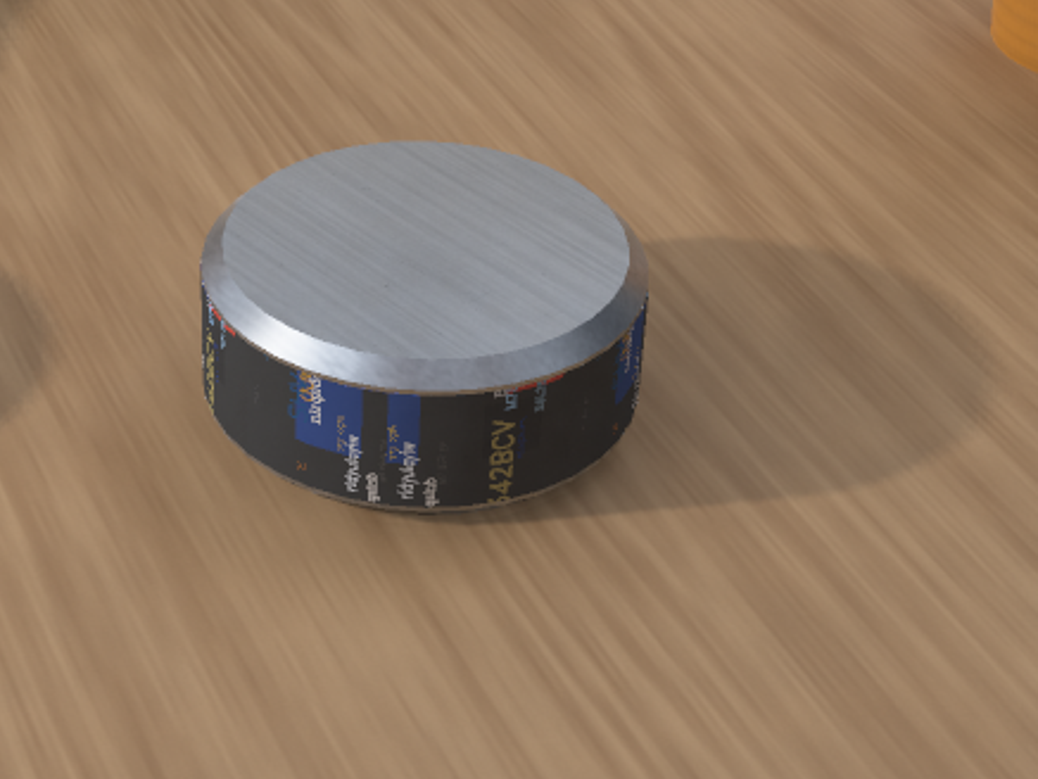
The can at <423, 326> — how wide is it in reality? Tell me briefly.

Roughly 8 centimeters.

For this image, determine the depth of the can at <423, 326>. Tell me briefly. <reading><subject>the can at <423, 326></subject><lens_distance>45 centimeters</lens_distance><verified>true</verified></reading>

The camera is 45 centimeters from the can at <423, 326>.

